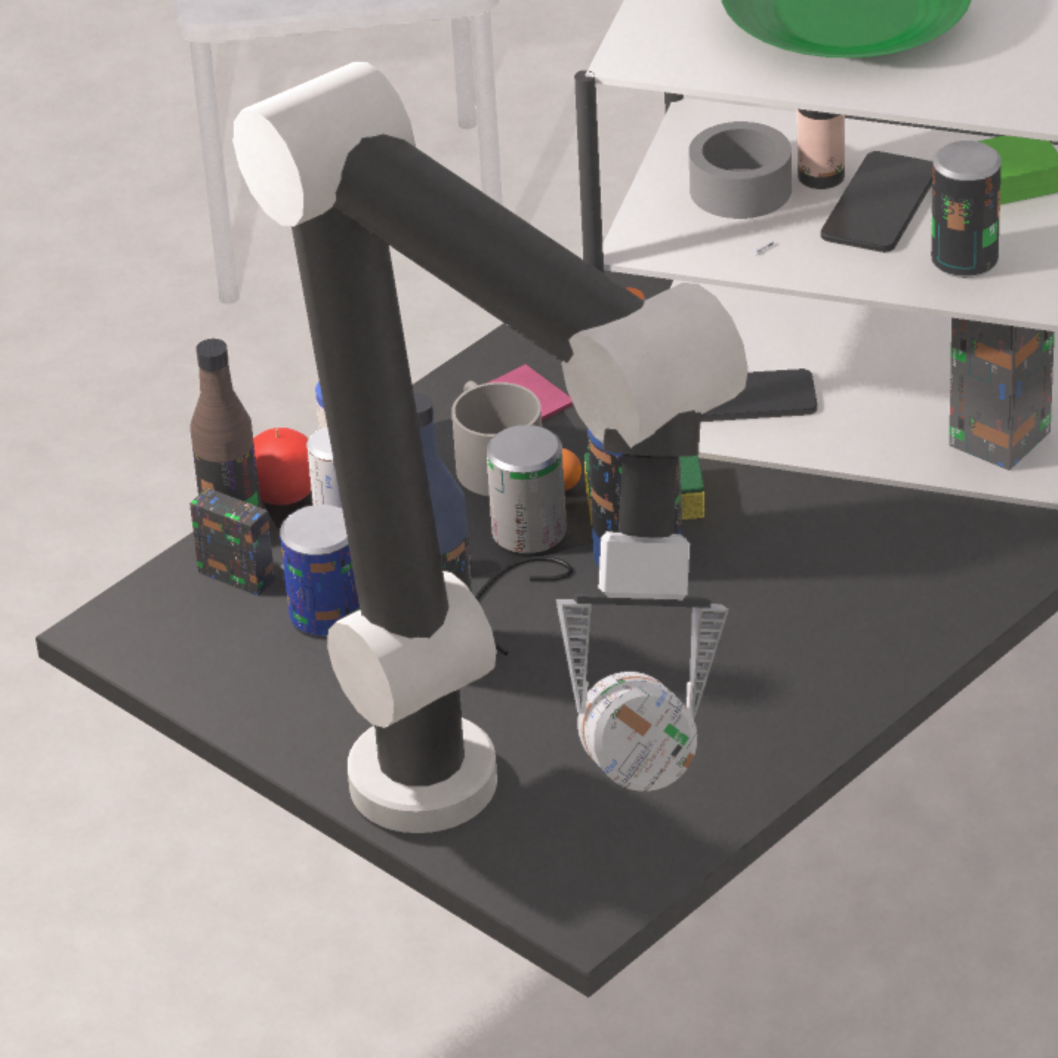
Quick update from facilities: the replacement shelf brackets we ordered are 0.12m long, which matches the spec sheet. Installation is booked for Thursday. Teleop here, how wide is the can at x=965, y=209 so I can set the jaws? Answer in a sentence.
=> Edge to edge, the can at x=965, y=209 spans 0.06m.
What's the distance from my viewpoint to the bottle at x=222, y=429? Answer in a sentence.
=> Along the camera's viewing axis, the bottle at x=222, y=429 is 3.99m out.
